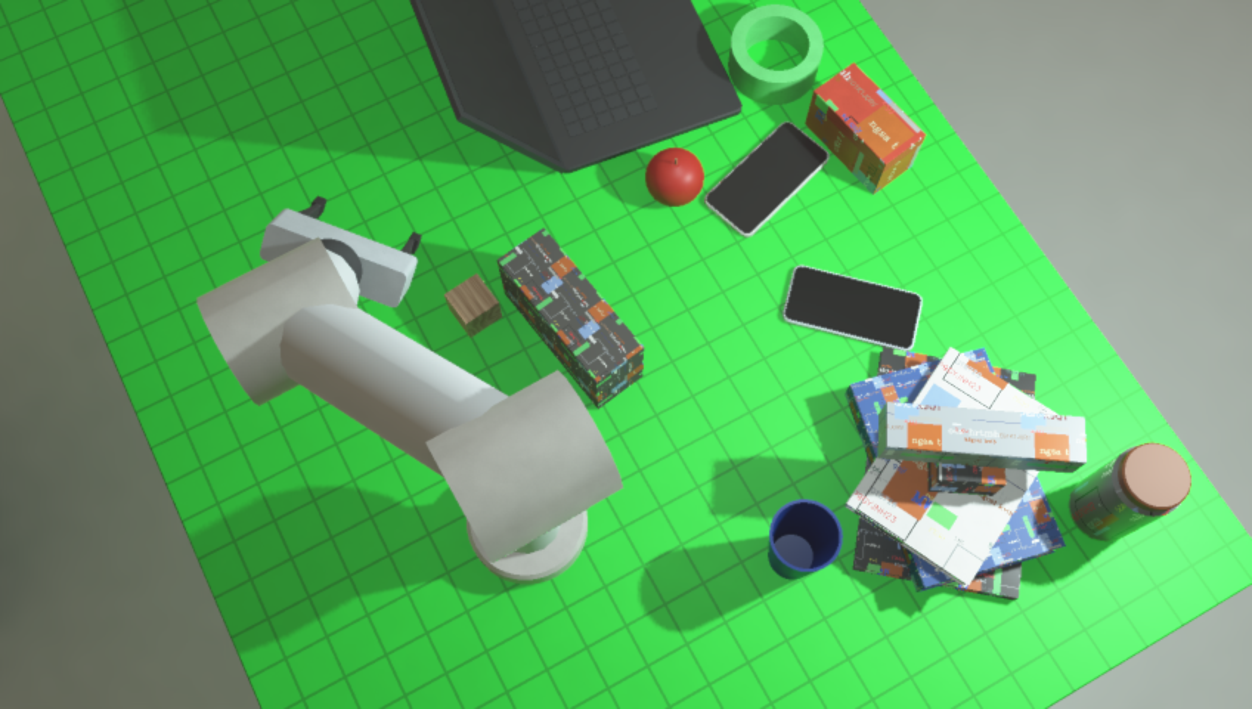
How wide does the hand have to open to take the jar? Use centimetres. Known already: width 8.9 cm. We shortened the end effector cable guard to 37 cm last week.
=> 8.9 cm
